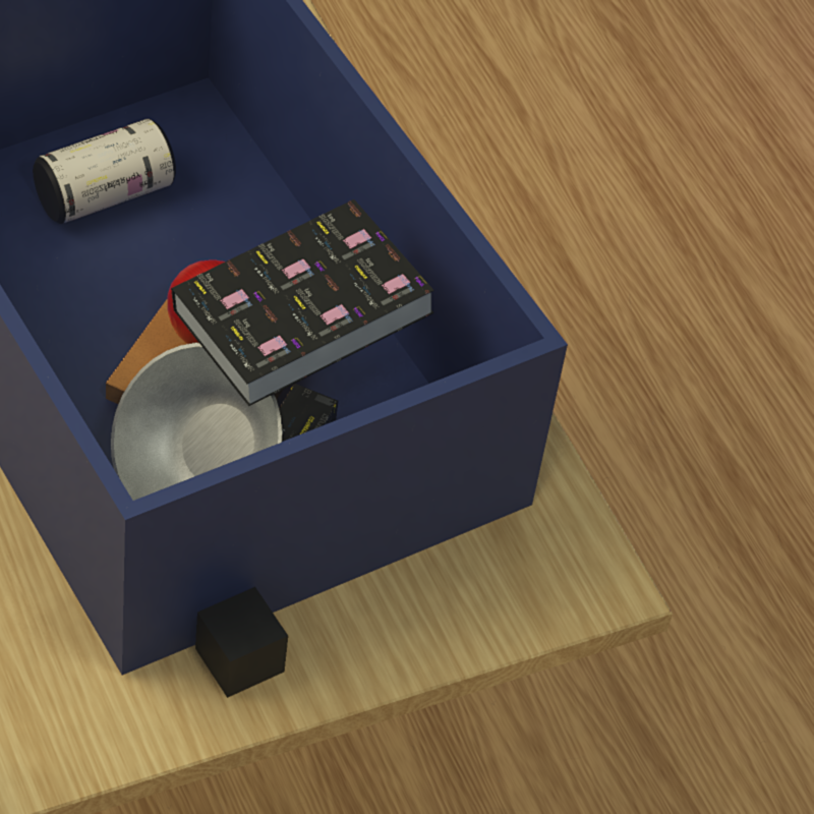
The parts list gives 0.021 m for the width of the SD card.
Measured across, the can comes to 0.06 m.
